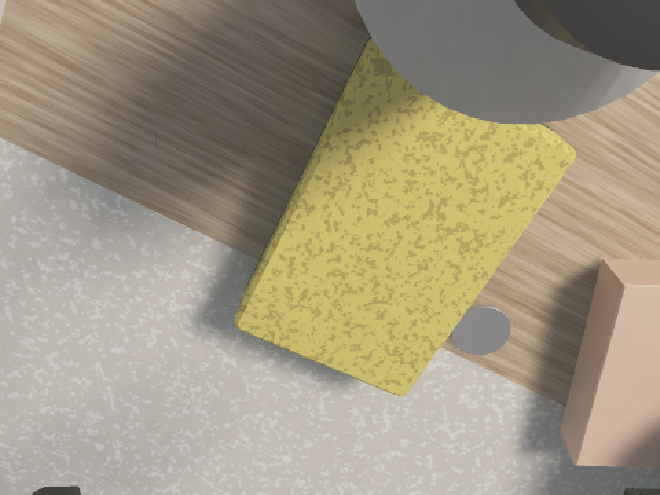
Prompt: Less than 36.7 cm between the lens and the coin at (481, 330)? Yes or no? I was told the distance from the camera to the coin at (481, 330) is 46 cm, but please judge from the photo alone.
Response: Yes.

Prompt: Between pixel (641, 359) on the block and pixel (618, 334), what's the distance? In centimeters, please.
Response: Looks like 1.6 cm.

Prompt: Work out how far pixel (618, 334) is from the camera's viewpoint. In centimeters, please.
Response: Around 21 cm.

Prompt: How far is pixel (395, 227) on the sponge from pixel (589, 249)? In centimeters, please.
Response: Approximately 8.7 cm.

